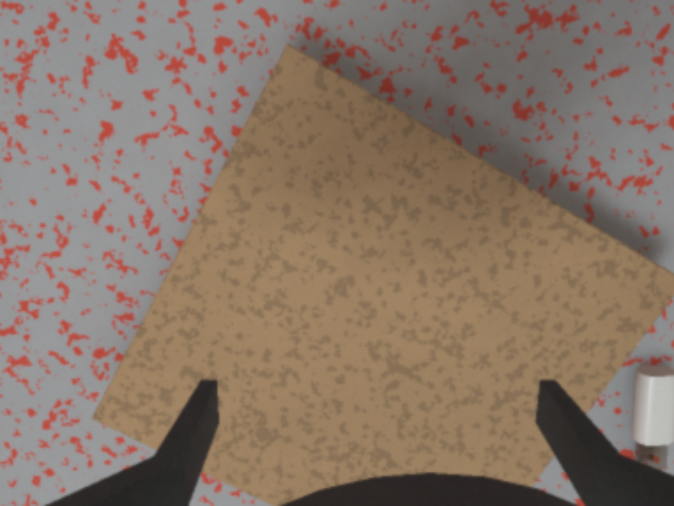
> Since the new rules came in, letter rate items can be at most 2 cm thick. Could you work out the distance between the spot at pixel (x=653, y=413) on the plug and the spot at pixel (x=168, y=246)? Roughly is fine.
Roughly 23 cm.
